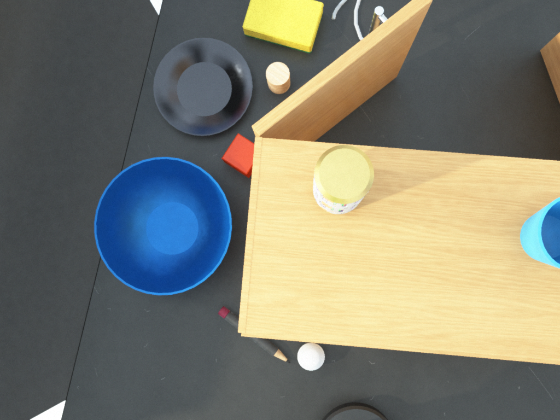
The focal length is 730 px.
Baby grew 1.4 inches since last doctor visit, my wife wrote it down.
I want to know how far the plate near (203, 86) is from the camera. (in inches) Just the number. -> 44.2
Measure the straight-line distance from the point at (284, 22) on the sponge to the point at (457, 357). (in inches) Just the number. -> 21.9
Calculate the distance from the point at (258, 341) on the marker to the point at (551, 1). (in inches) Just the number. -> 26.7
